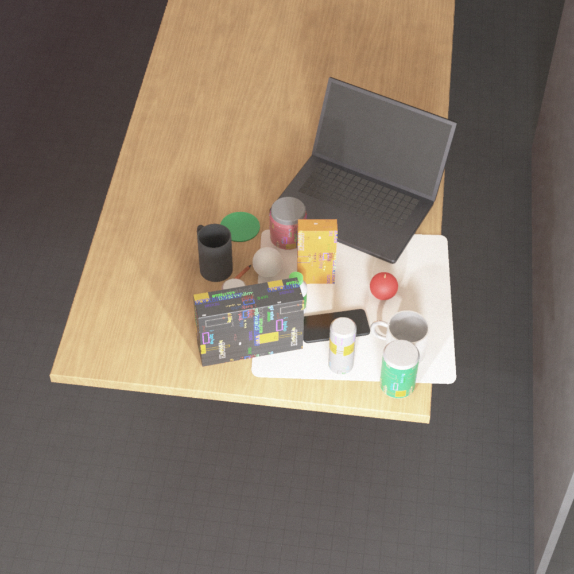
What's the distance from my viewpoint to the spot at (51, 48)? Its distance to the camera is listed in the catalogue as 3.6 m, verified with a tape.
3.6 m
